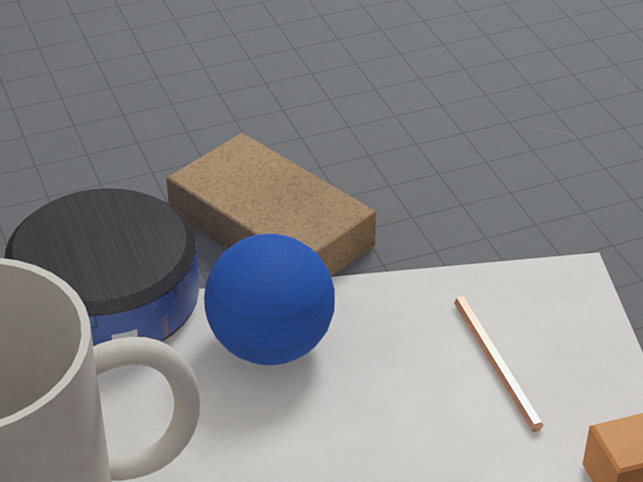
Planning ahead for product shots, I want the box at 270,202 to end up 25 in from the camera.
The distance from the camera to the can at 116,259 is 24.9 in.
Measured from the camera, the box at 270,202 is 26.9 in away.
